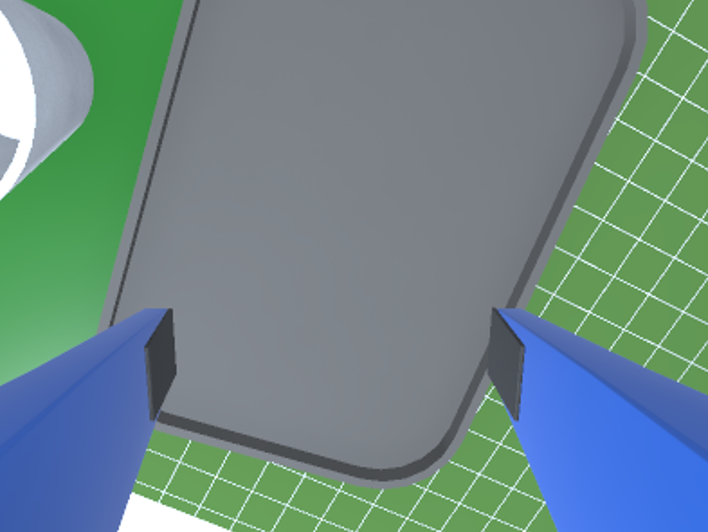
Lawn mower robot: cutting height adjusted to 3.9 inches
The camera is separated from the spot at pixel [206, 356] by 10 inches.
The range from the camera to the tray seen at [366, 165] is 9.2 inches.
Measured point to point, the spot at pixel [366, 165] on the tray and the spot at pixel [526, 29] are 2.9 inches apart.
